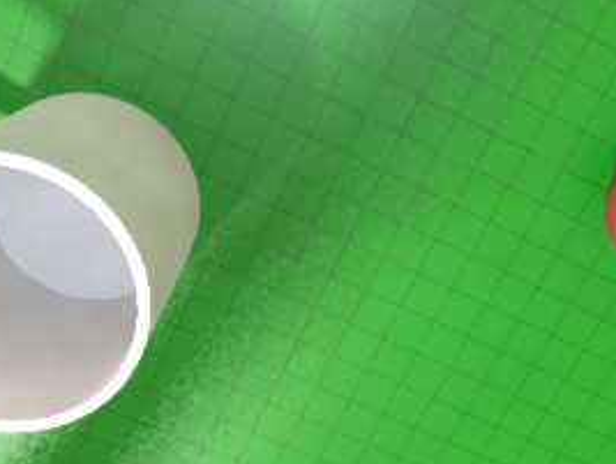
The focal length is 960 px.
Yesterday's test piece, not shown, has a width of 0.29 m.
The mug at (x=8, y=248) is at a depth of 0.34 m.
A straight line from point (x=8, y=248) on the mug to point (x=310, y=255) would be 0.1 m long.
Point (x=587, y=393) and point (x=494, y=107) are 0.11 m apart.
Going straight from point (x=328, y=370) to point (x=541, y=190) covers 0.1 m.
